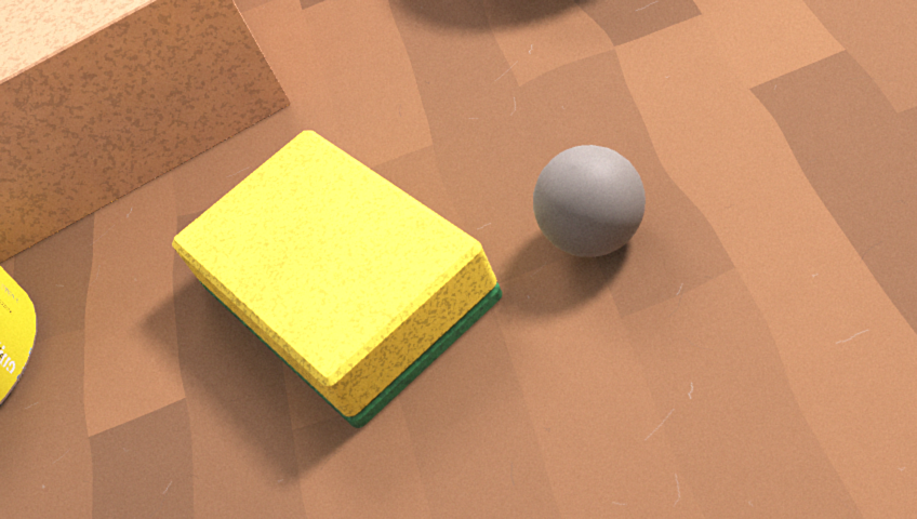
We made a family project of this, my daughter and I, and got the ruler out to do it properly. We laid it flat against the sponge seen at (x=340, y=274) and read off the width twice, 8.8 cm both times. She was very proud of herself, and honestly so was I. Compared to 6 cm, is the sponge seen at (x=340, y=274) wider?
Yes
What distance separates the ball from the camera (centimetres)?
Approximately 45.1 cm
